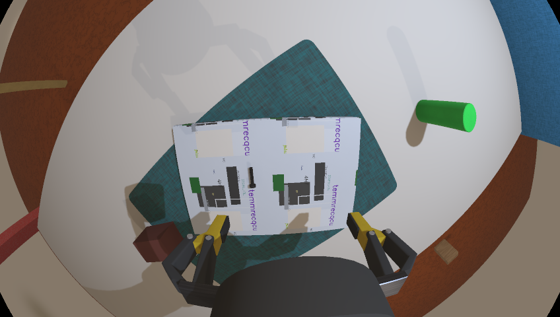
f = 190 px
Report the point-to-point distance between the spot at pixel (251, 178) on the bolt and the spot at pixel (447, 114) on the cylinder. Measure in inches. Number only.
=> 9.6
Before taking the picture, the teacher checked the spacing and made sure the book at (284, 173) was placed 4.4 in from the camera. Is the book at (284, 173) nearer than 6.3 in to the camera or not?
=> yes
